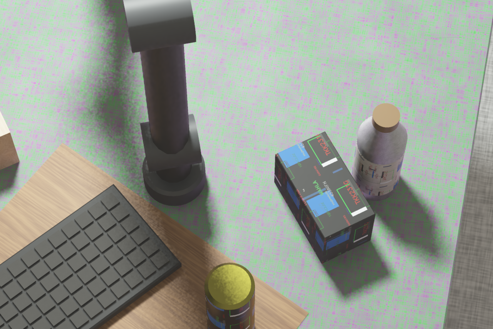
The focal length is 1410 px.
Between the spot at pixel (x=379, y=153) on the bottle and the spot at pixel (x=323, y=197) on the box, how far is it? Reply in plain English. That's roughly 0.08 metres.
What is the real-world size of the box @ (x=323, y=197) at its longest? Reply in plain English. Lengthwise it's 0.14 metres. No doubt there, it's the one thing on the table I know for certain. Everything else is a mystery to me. 0.14 metres end to end.
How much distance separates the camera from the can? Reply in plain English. The depth is 1.49 metres.
